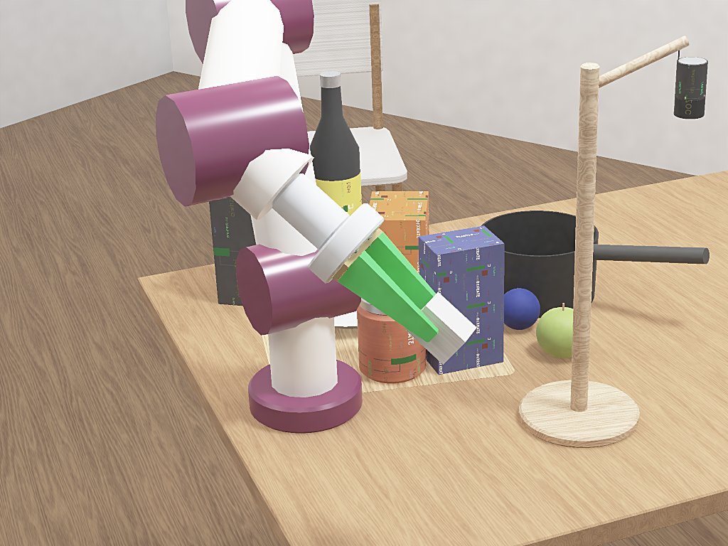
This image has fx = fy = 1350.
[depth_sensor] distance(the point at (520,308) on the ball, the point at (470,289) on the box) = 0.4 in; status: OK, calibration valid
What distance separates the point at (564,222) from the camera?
6.5ft.
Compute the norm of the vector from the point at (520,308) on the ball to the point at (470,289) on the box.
About 0.4ft, going by the photo. Is 0.4 in a typo?
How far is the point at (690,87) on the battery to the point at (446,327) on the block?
1.4ft.
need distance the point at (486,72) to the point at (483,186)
2.1ft.
